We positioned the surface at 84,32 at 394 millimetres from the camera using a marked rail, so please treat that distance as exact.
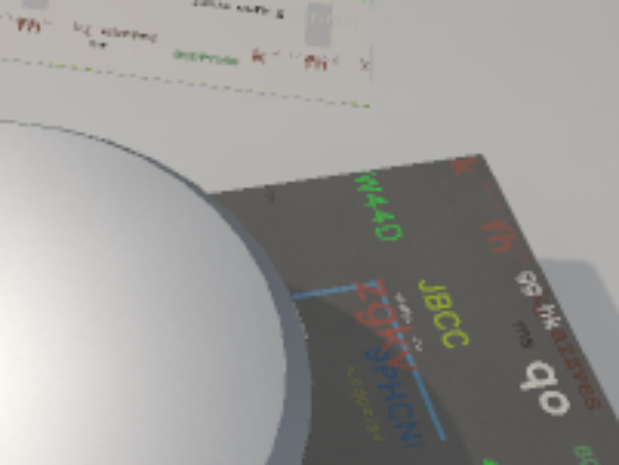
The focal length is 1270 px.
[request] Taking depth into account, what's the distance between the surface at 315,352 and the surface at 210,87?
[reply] The segment joining the surface at 315,352 and the surface at 210,87 has a length of 131 millimetres.
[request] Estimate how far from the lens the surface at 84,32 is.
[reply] The surface at 84,32 has a depth from the camera of 394 millimetres.
